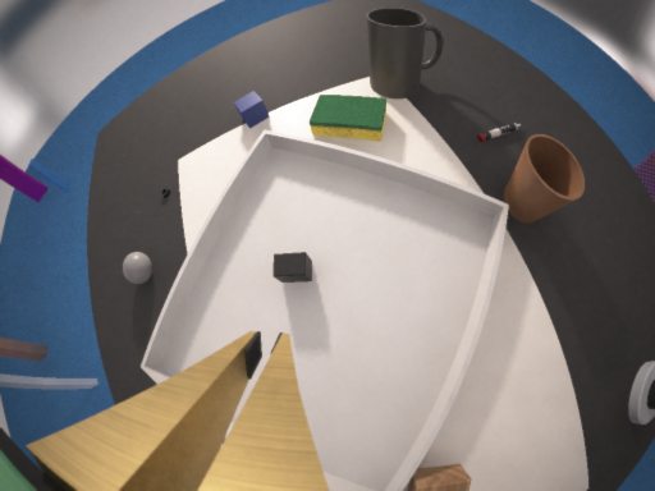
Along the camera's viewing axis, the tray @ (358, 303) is 23.1 centimeters out.
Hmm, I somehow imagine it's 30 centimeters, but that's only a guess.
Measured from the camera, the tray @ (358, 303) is 23.1 centimeters away.
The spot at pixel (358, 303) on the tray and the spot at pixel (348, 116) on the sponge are 20.8 centimeters apart.
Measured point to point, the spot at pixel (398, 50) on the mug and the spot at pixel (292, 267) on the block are 27.2 centimeters apart.
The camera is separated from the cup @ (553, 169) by 19.9 centimeters.
